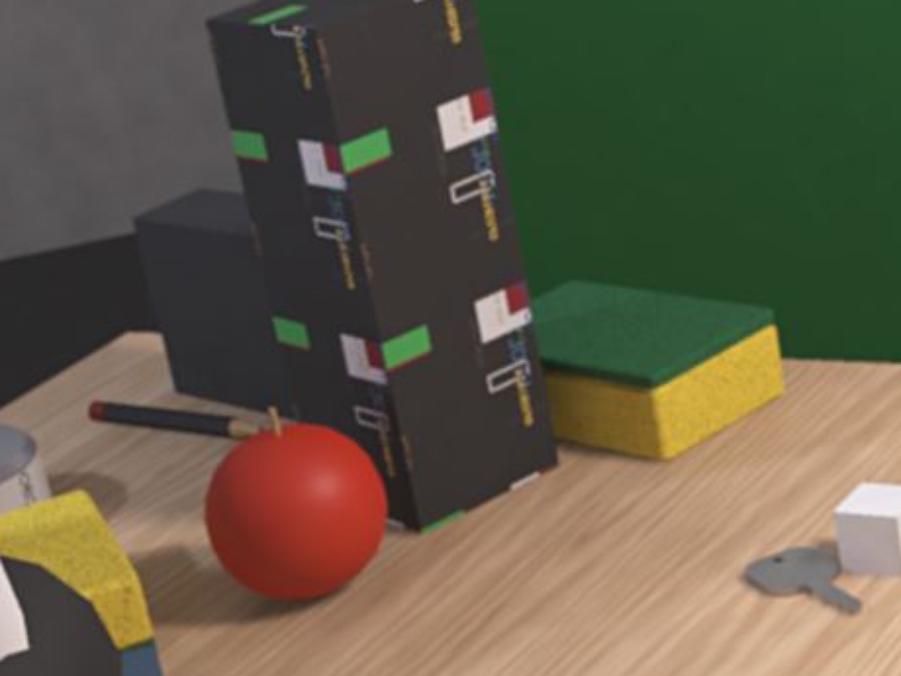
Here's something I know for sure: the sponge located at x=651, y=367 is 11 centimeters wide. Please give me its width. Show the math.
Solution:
Real size ≈ 11.0 cm (given)
Answer: 11.0 cm
